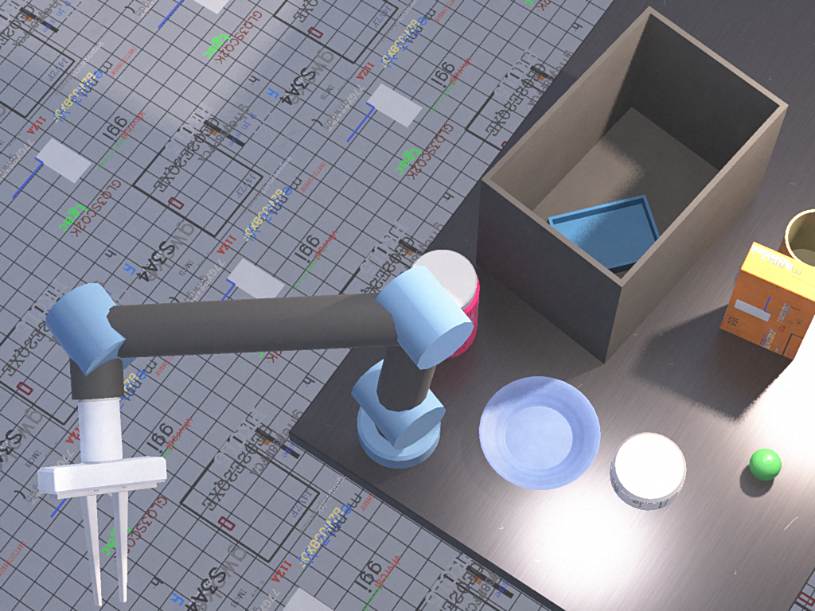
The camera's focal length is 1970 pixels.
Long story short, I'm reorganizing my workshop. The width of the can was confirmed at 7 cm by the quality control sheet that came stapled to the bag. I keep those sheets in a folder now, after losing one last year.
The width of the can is 7 cm.
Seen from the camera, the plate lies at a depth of 187 cm.
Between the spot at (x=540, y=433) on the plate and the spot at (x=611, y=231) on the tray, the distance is 23 cm.
